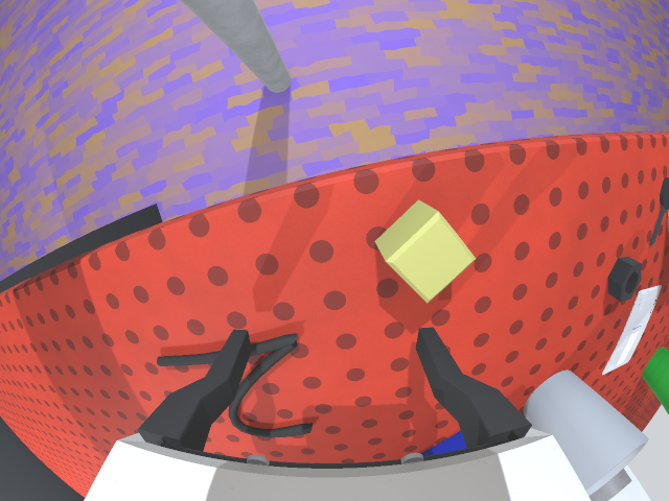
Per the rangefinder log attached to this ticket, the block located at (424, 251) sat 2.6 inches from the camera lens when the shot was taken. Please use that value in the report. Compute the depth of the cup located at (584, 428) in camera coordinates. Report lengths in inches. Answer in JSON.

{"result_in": 2.9}

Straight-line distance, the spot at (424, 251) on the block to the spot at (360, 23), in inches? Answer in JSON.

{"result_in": 31.2}

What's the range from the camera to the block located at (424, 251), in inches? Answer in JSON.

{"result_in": 2.6}

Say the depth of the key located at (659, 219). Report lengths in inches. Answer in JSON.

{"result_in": 3.3}

